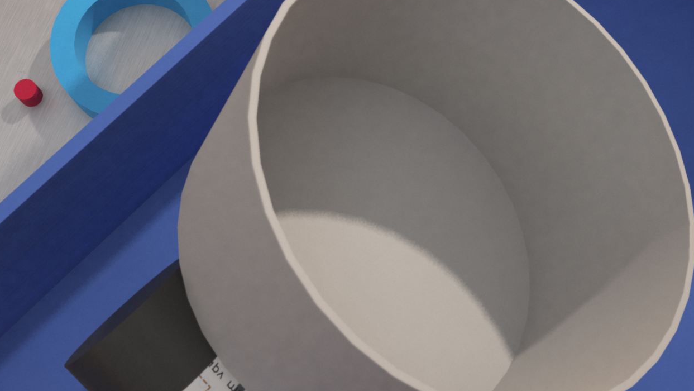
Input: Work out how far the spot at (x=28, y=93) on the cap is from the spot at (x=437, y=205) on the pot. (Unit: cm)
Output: ~28cm.
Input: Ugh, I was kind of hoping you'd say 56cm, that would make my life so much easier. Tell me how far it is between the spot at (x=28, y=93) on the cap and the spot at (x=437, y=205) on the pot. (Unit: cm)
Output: ~28cm.
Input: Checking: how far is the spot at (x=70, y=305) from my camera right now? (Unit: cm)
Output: ~51.9cm.
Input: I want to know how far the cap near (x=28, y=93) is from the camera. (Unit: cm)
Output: ~54.5cm.
